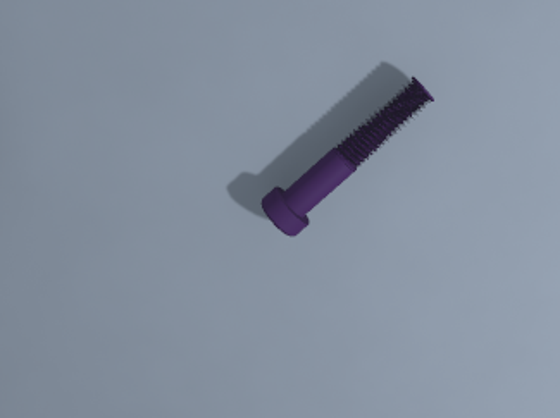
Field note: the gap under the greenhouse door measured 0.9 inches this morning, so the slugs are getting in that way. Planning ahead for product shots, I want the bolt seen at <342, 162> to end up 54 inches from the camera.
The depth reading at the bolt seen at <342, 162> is 12.6 inches.
